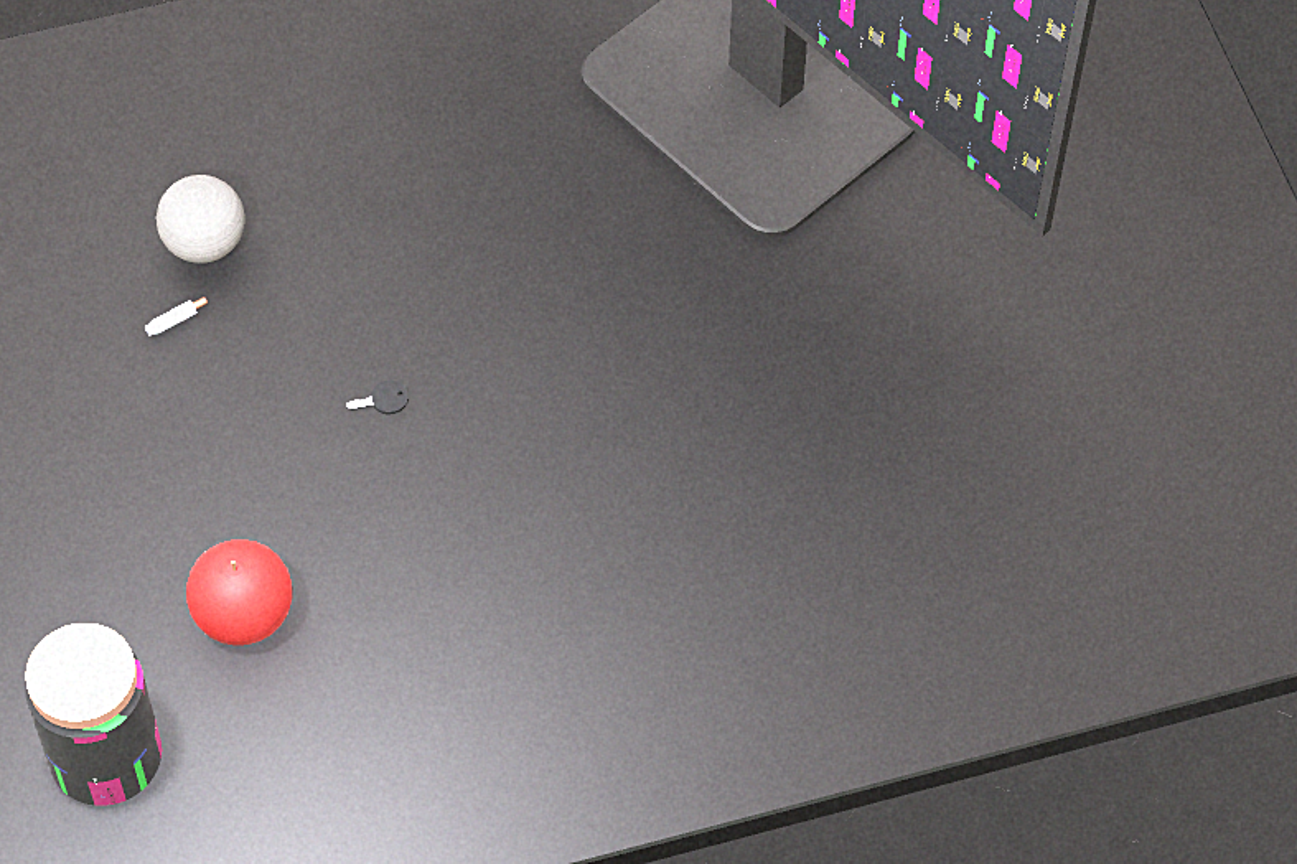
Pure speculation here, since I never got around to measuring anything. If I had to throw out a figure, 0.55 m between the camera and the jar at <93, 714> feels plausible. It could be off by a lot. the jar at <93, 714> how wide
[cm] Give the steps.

Depth ≈ 205.2 cm
Endpoints: (39, 732), (147, 696)
Apparent size = sqrt((147 - 39)^2 + (732 - 696)^2) = 114 px
Focal length ≈ 3240 px
Actual size = depth * apparent size / focal length = 205.2 * 114 / 3240 = 7.2 cm
